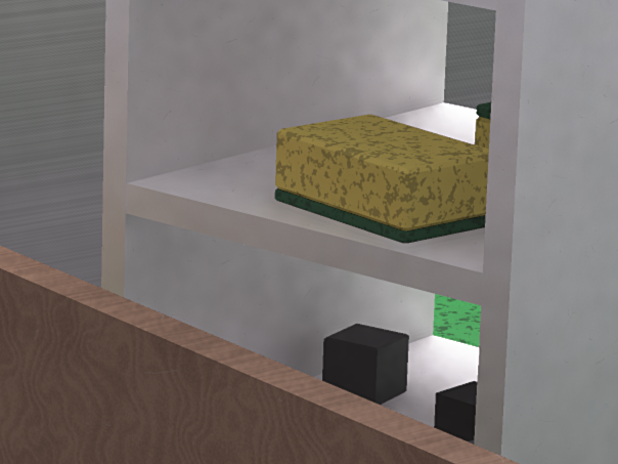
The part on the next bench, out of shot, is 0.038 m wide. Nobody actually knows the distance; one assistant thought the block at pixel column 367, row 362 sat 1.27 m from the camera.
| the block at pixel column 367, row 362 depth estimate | 1.66 m |
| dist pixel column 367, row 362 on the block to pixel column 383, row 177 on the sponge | 0.21 m |
